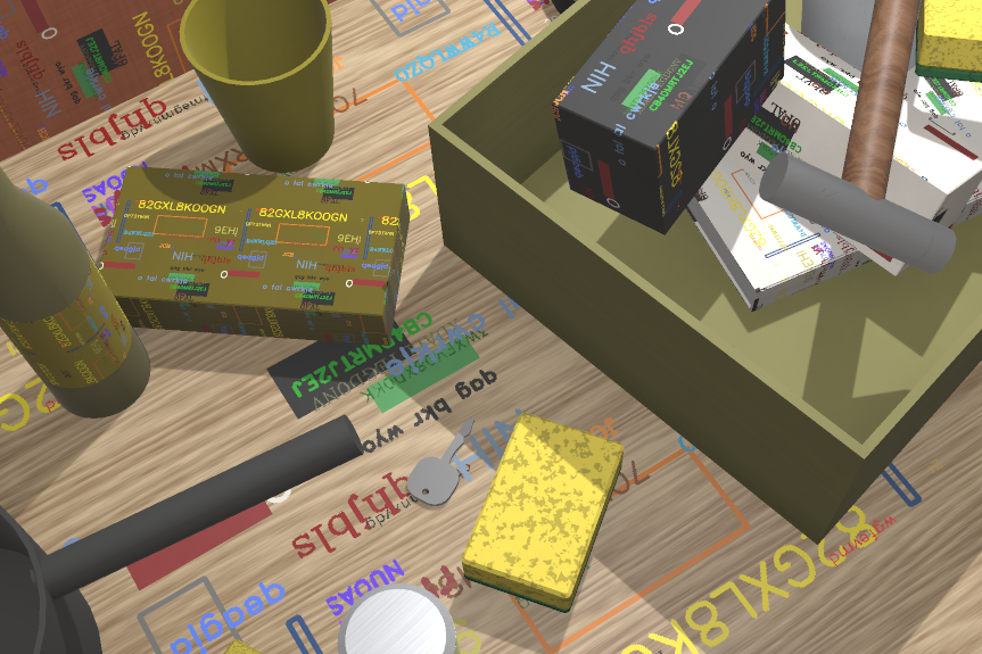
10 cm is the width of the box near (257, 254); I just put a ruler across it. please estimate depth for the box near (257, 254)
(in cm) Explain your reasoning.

Physical span = 10.0 cm (your figure)
Edges: (247, 334), (258, 174)
Span in pixels = √((258 − 247)² + (334 − 174)²) = 160 px
Focal length ≈ 1270 px
Distance = focal length × physical span / span in pixels = 1270 × 10.0 / 160 = 79.4 cm
